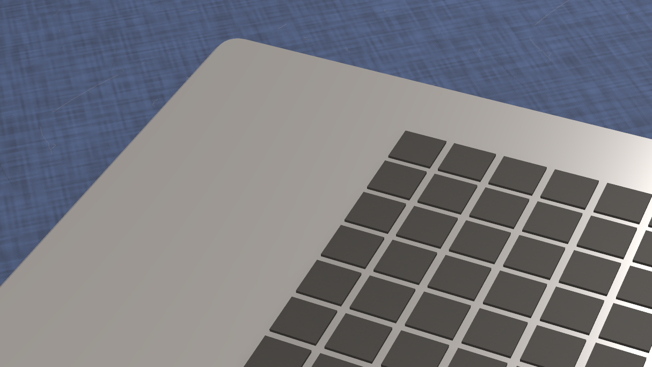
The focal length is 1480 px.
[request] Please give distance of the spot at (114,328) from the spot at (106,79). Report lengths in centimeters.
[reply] 15.4 centimeters
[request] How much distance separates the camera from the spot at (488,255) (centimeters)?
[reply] 48.6 centimeters
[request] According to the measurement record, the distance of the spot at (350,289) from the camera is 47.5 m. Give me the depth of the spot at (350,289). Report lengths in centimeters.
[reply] Roughly 47.5 centimeters. The 47.5 m figure must have the wrong number or unit.
